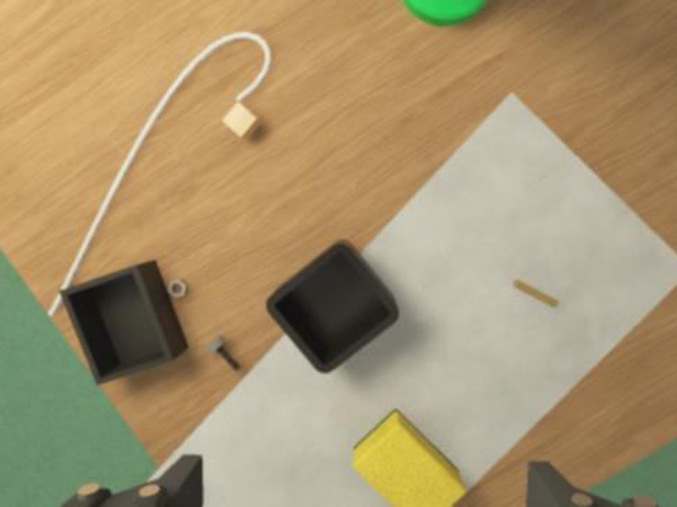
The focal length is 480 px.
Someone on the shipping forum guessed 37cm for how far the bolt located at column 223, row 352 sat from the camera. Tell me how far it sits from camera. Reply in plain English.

The z-distance from the camera to the bolt located at column 223, row 352 is 47.1cm.

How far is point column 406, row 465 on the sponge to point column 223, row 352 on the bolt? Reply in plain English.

In the real scene, point column 406, row 465 on the sponge and point column 223, row 352 on the bolt are separated by 20.5cm, point to point.

